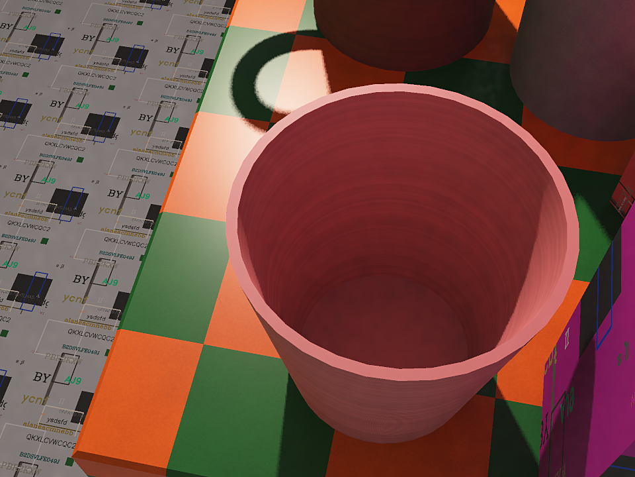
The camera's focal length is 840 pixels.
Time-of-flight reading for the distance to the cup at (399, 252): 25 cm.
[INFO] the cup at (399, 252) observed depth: 25 cm
